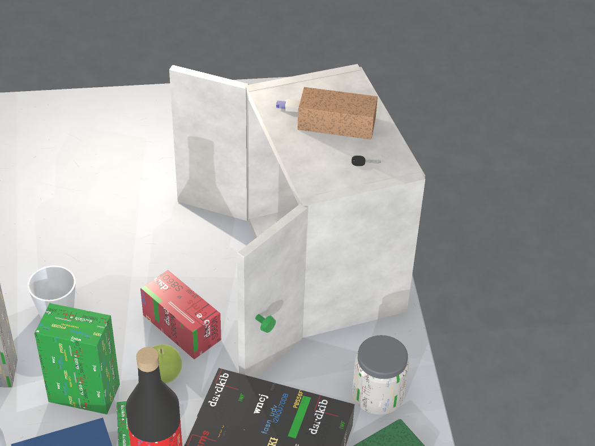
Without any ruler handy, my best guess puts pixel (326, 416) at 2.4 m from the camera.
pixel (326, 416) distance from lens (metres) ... 1.88
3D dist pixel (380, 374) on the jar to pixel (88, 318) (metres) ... 0.46
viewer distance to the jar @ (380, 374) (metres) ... 1.89
